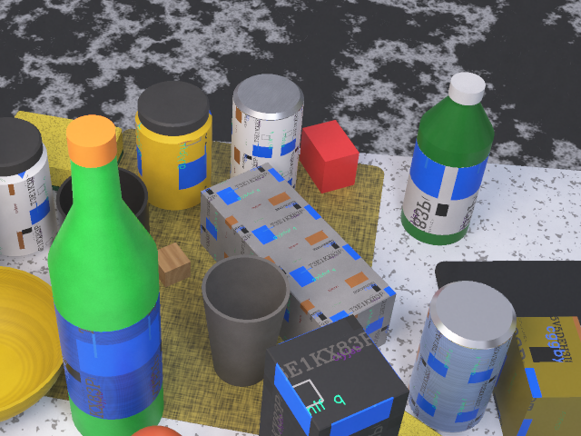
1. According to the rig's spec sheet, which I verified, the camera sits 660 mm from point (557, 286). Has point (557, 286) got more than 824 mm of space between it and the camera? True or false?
false
